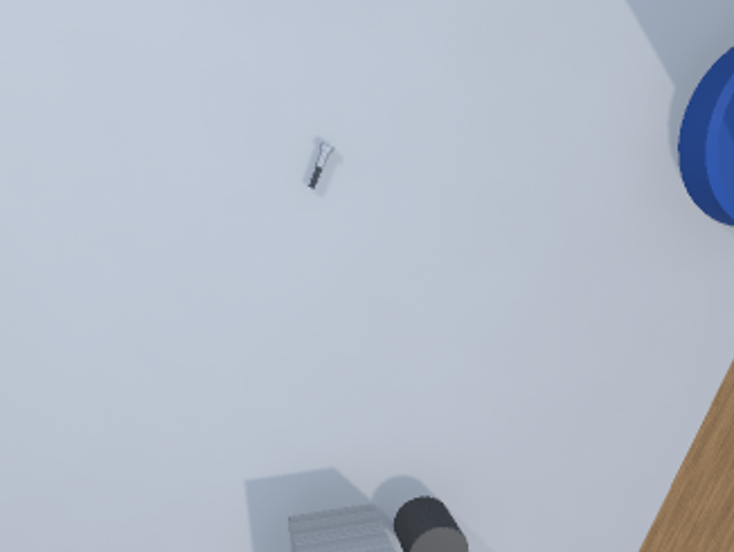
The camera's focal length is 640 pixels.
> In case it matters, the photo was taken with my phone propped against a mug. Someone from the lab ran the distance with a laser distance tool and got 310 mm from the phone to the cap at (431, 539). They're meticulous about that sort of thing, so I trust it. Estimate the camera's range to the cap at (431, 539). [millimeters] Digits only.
310
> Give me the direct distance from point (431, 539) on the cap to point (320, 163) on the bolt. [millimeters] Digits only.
187
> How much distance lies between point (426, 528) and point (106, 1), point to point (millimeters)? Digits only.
273
